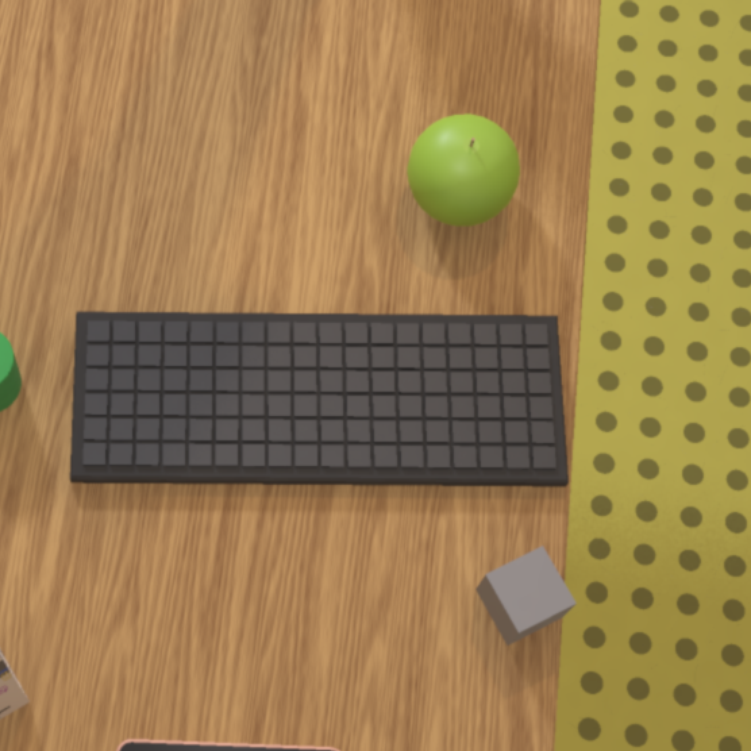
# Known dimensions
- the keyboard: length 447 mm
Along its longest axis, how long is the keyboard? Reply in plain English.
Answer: 447 mm end to end.
